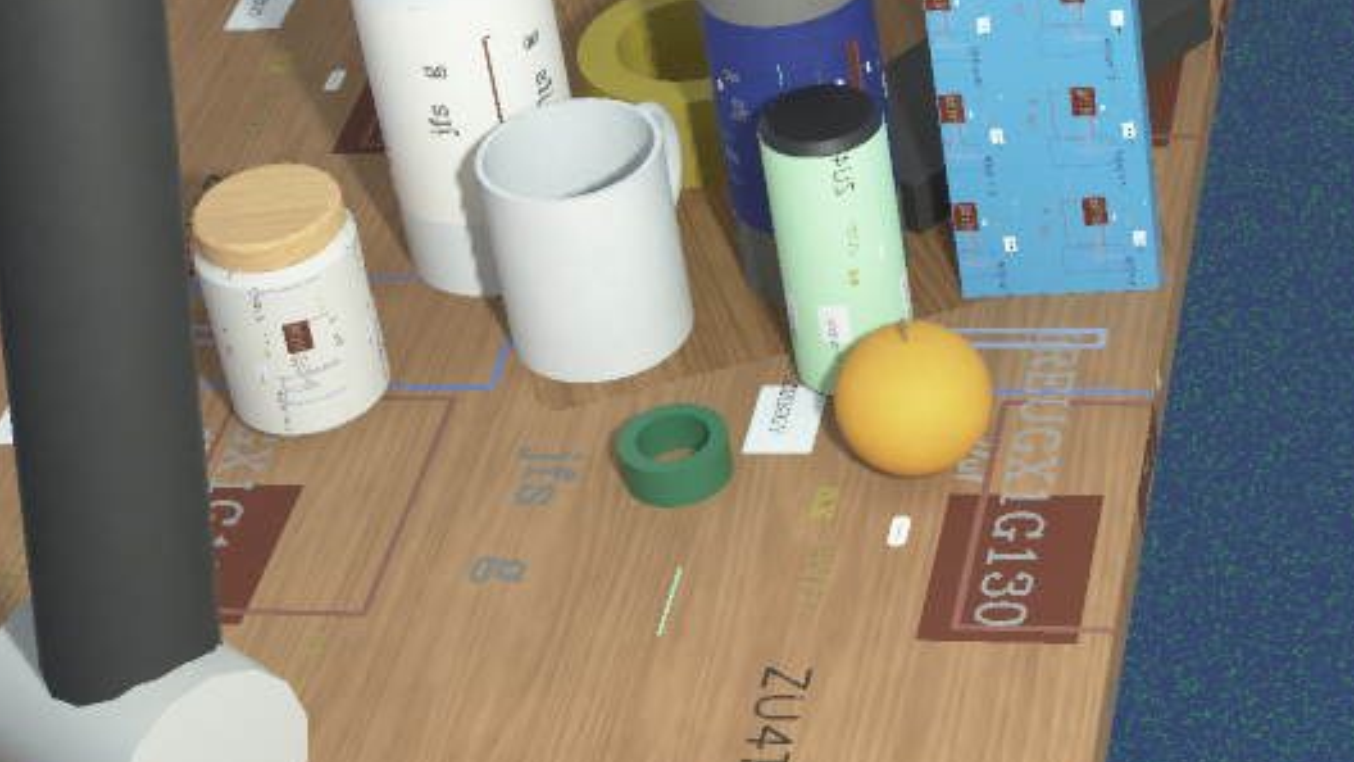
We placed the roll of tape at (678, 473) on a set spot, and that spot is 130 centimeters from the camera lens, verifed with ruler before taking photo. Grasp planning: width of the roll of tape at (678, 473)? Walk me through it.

Distance ≈ 130.0 cm (from the question)
Edge pixels: (621, 466), (729, 444)
Span in the image = sqrt((729 - 621)^2 + (466 - 444)^2) = 110 px
Focal length ≈ 3740 px
Actual span = distance * span in the image / focal length = 130.0 * 110 / 3740 = 3.8 cm
